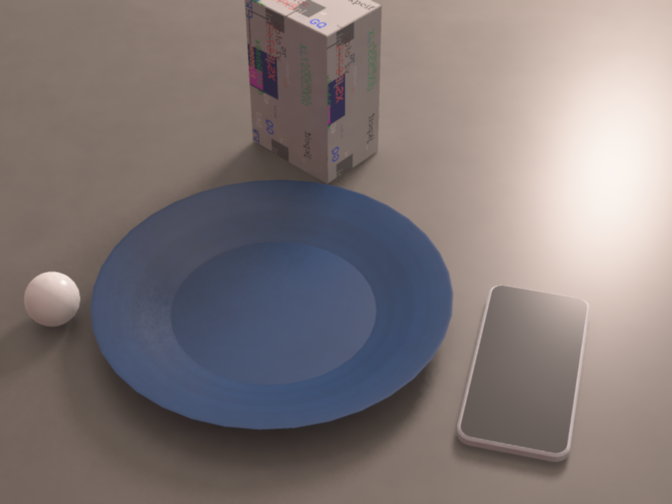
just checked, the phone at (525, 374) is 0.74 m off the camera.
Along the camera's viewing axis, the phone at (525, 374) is 0.74 m out.
